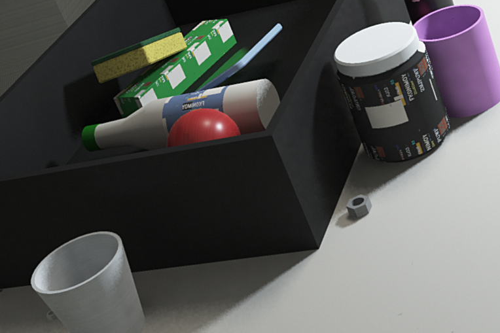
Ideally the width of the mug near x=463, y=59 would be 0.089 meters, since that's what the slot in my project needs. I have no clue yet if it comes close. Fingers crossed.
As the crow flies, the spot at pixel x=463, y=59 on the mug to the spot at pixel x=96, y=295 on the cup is 0.405 meters.
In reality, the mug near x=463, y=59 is 0.065 meters wide.
